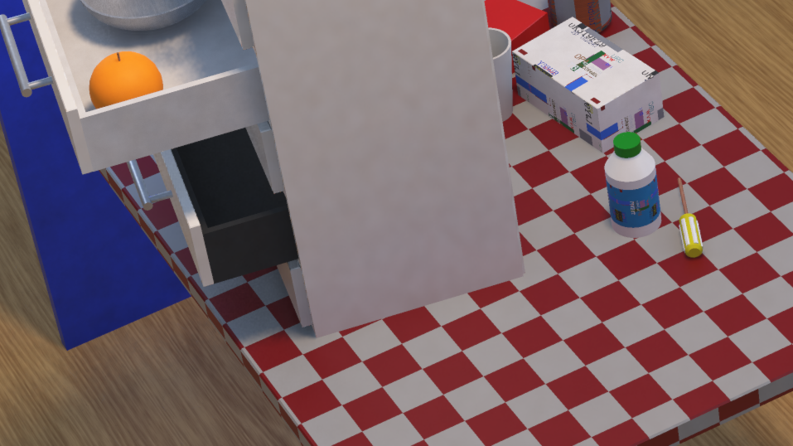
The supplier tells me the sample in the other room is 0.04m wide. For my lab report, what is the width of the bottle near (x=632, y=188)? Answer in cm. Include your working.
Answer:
Distance from the camera ~ 342.7 cm
Endpoints: (606, 187), (656, 182)
Apparent size = sqrt((656 - 606)**2 + (187 - 182)**2) = 50 px
Focal length ~ 3100 px
Real size = distance from the camera * apparent size / focal length = 342.7 * 50 / 3100 = 5.5 cm
